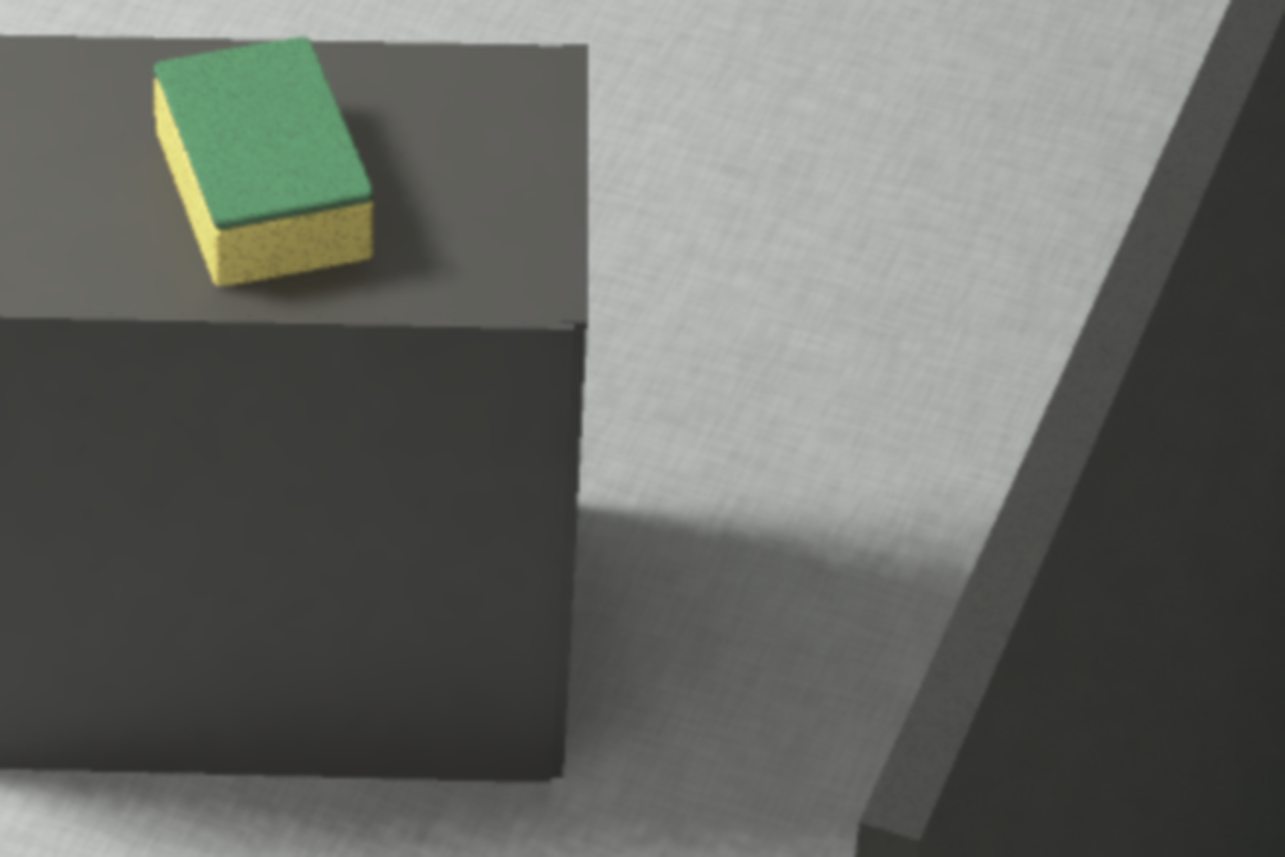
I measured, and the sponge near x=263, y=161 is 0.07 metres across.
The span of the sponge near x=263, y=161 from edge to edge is 0.07 metres.
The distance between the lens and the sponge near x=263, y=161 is 1.93 metres.
